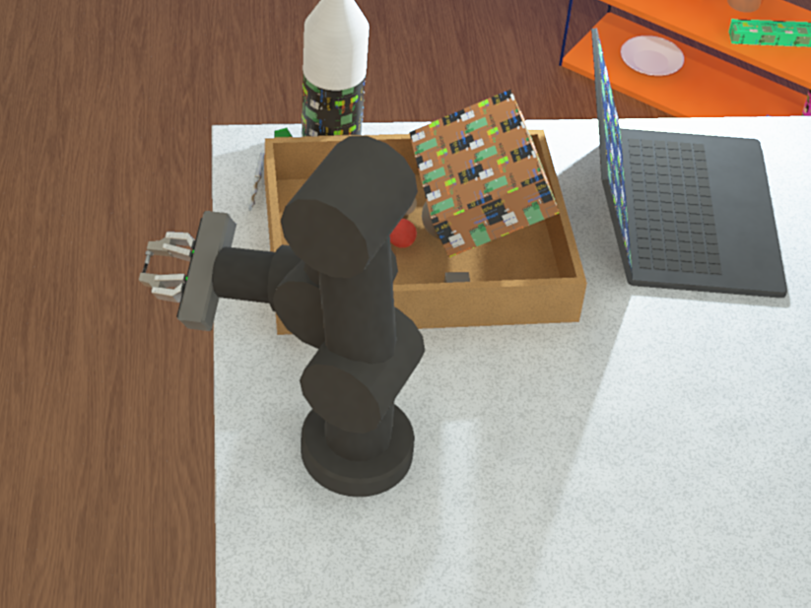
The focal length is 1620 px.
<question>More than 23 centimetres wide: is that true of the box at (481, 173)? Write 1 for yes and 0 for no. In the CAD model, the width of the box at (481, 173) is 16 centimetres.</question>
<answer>0</answer>
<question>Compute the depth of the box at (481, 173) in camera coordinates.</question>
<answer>approx. 218 centimetres</answer>
